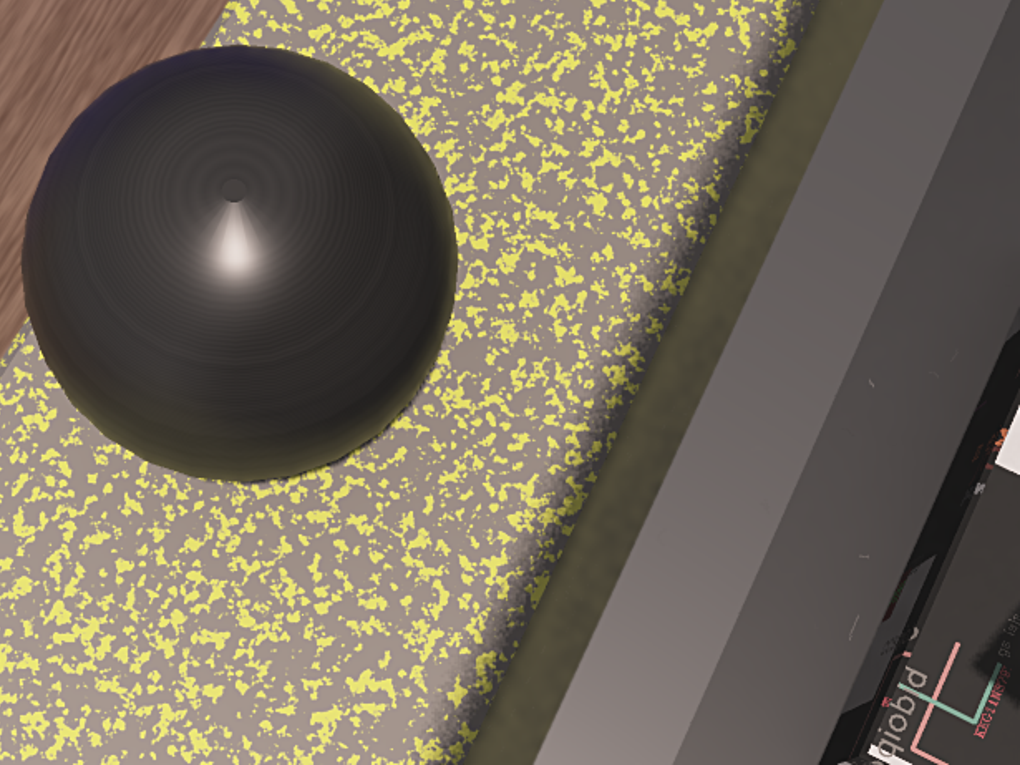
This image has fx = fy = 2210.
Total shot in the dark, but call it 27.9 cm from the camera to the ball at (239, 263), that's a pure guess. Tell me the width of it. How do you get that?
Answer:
Depth ≈ 29.6 cm
Endpoints: (33, 194), (445, 331)
Apparent span = sqrt((445 - 33)^2 + (331 - 194)^2) = 434 px
Physical span = depth * apparent span / focal length = 29.6 * 434 / 2210 = 5.8 cm
